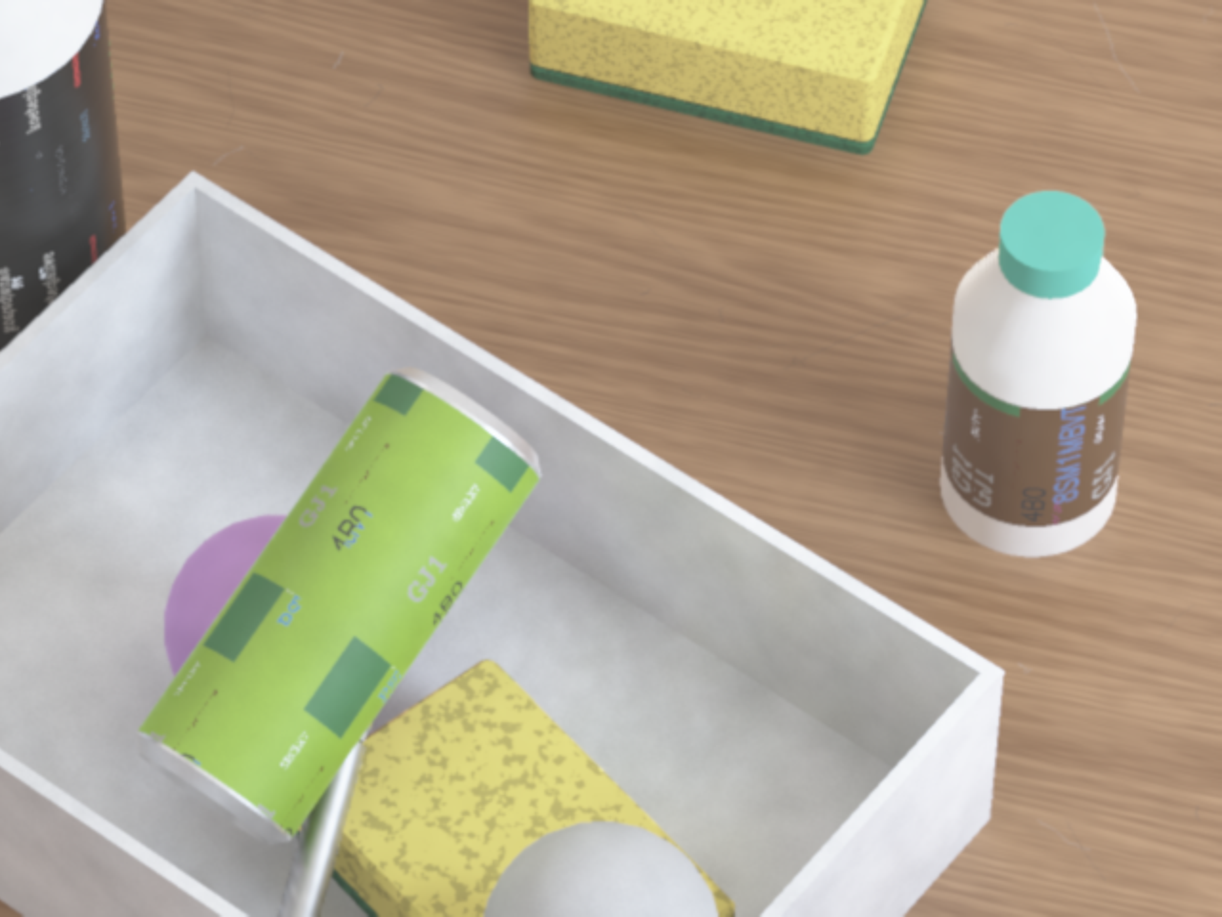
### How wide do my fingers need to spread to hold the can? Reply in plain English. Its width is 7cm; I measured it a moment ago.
7cm

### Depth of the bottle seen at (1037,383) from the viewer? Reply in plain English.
Depth: 246cm.

